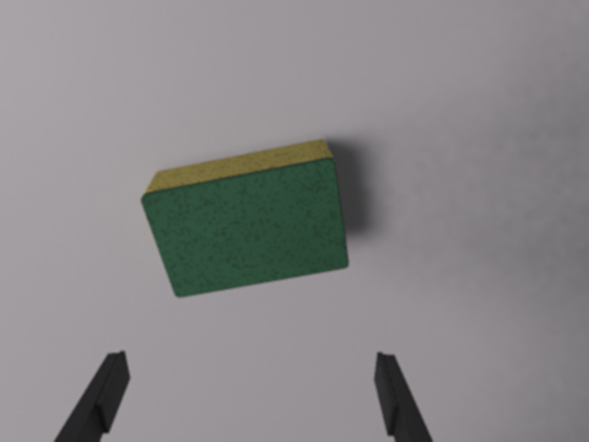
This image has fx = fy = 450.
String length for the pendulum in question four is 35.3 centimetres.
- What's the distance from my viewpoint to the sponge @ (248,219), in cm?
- 23.6 centimeters.
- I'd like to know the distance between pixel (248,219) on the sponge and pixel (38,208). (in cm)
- 13.5 centimeters.
